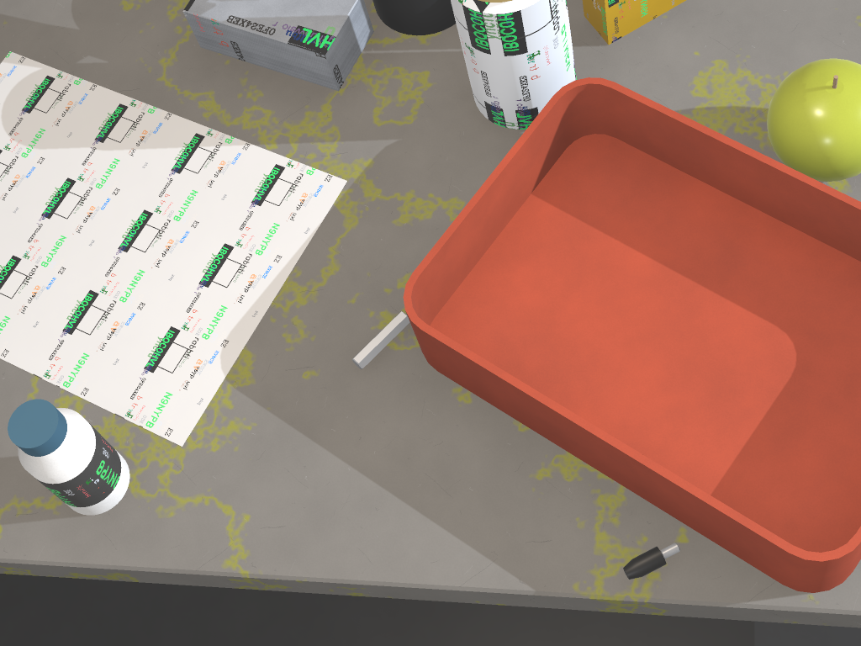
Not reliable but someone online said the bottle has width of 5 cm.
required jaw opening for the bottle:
4 cm
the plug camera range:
78 cm
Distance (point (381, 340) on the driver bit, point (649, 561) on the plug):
22 cm
